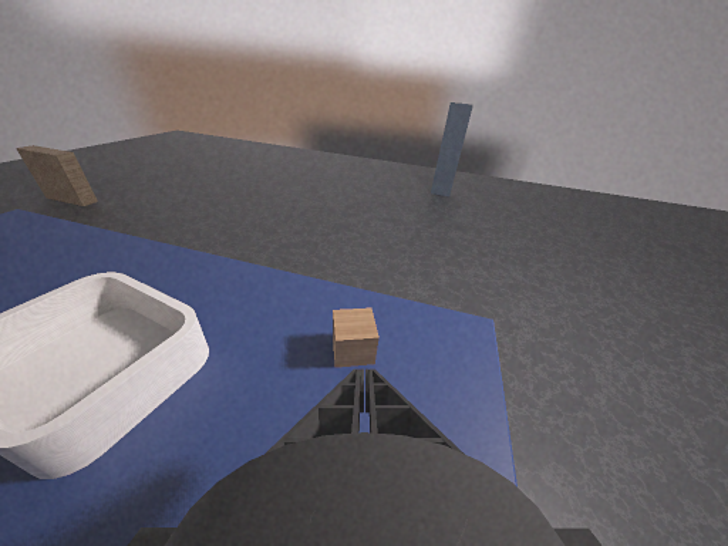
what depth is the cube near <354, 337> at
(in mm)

220 mm.

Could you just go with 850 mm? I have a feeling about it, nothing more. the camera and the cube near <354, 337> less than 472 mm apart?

Yes.

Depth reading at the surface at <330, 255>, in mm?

2097 mm.

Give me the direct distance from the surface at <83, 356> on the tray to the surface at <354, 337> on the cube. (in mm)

217 mm.

